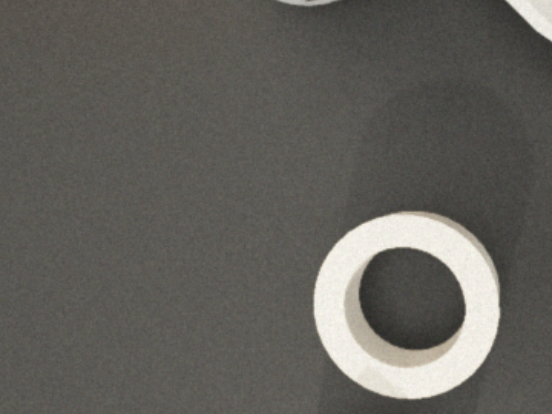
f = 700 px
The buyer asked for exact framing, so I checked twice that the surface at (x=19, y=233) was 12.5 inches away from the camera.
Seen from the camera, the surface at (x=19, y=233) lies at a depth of 12.5 inches.
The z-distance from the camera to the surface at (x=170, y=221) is 11.6 inches.
